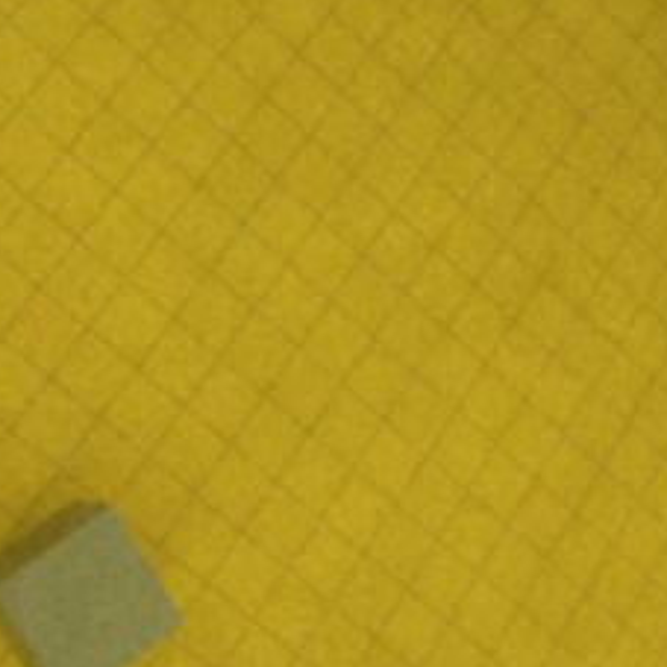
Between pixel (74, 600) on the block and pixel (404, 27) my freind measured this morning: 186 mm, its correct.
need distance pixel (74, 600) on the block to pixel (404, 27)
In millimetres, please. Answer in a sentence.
You said it's 186 mm.
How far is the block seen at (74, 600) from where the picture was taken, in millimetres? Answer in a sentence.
It's 320 mm away.
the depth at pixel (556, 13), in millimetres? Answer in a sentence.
It's 427 mm away.
